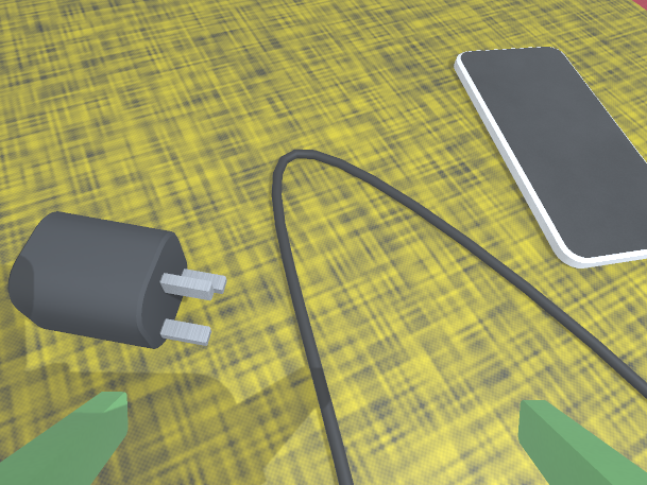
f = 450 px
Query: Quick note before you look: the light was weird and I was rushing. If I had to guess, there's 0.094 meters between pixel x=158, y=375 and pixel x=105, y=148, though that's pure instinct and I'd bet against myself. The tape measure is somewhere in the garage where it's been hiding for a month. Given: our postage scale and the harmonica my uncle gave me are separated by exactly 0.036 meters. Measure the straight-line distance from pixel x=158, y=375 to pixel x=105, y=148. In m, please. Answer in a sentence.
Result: The 3D distance between pixel x=158, y=375 and pixel x=105, y=148 comes to 0.125 meters.
